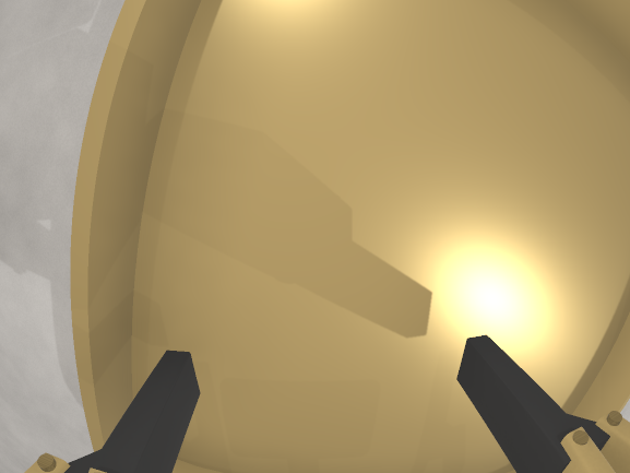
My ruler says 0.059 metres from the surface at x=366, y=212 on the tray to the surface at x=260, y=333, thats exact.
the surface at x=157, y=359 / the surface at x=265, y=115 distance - 0.105 metres.
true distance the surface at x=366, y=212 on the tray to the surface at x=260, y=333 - 0.059 metres.
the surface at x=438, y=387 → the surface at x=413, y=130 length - 0.112 metres.
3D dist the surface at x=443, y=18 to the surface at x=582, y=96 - 0.08 metres.
